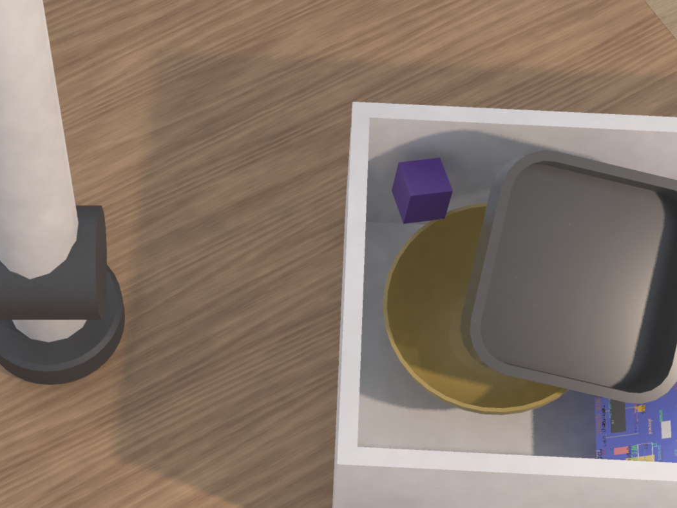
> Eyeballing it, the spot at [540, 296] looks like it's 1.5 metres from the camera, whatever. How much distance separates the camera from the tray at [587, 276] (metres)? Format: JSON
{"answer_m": 1.3}
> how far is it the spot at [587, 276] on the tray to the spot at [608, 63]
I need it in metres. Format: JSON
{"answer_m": 0.3}
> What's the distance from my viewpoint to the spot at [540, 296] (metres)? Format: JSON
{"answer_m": 1.3}
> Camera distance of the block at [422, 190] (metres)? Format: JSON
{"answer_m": 1.4}
